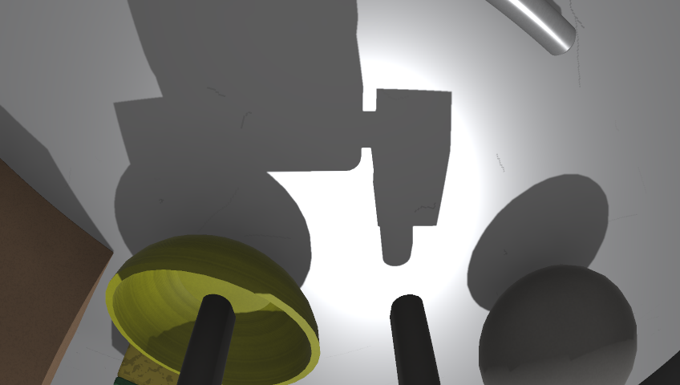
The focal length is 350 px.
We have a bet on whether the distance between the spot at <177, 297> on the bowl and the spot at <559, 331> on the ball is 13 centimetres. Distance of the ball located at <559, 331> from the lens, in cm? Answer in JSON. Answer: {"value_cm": 9.2}
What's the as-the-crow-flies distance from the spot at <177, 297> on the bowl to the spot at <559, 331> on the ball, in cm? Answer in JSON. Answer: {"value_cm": 15}
